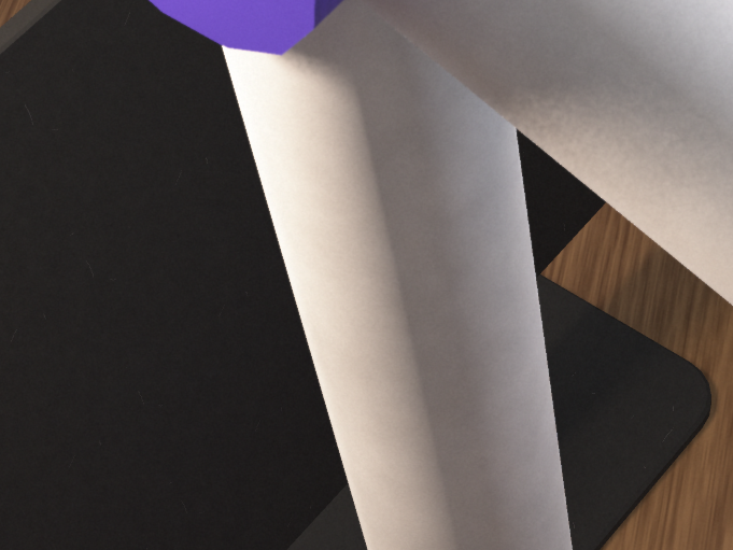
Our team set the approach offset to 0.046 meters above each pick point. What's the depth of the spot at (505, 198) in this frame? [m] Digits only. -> 0.508
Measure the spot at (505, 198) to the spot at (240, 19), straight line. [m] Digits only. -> 0.112
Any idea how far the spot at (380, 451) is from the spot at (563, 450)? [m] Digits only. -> 0.496
